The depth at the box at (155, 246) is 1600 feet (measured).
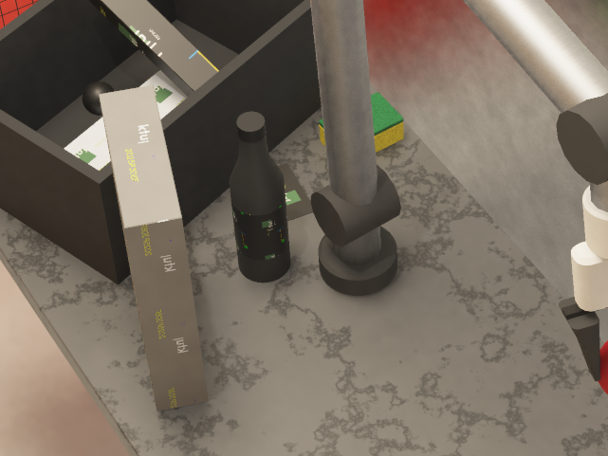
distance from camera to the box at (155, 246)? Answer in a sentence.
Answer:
I think there's been a mix-up: it looks like 6.3 feet, not 1600 feet.
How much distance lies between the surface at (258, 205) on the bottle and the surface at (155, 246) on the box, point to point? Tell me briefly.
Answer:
0.8 feet or so.
